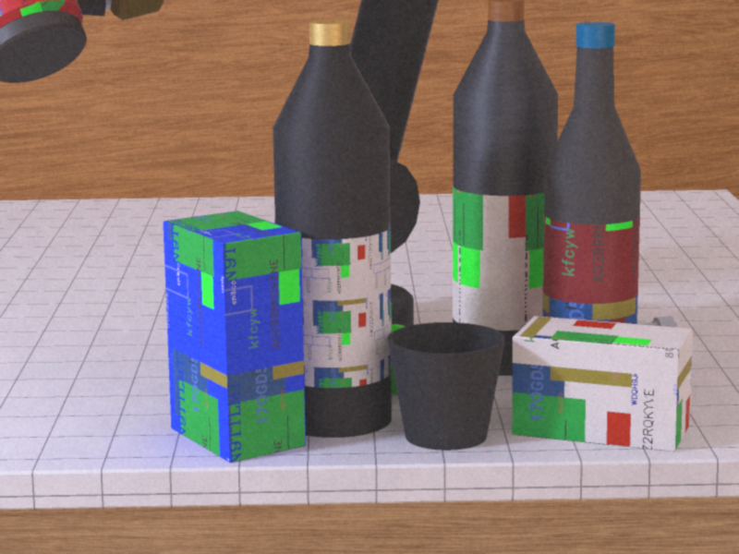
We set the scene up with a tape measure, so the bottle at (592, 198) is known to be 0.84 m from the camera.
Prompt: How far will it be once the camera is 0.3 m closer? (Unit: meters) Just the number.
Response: 0.54

